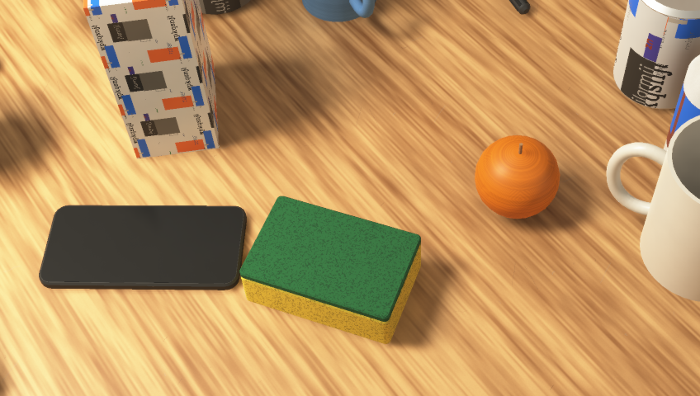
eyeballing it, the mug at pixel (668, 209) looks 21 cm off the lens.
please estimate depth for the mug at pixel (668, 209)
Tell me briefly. 70.1 cm.
